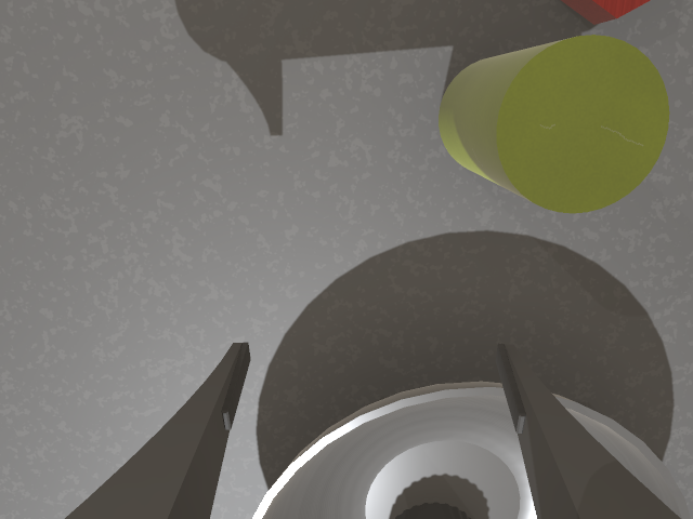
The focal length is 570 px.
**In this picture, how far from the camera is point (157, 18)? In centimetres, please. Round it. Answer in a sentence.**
In camera coordinates, point (157, 18) has a depth of 20 centimeters.

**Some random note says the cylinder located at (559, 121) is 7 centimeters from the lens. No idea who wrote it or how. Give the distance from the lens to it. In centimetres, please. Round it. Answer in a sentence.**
The cylinder located at (559, 121) is at a depth of 14 centimeters.

